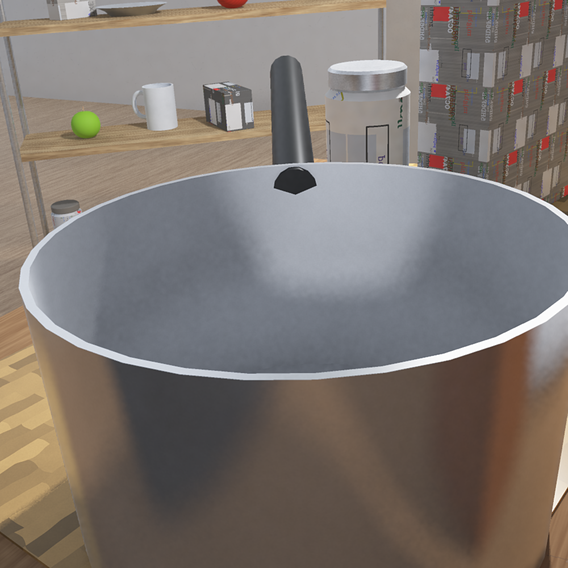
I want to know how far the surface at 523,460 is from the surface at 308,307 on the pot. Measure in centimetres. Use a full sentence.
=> The distance from the surface at 308,307 on the pot to the surface at 523,460 is 18.4 centimeters.
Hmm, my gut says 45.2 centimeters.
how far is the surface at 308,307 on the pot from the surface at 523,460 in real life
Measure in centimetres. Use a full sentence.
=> The 3D distance between the surface at 308,307 on the pot and the surface at 523,460 comes to 18.4 centimeters.
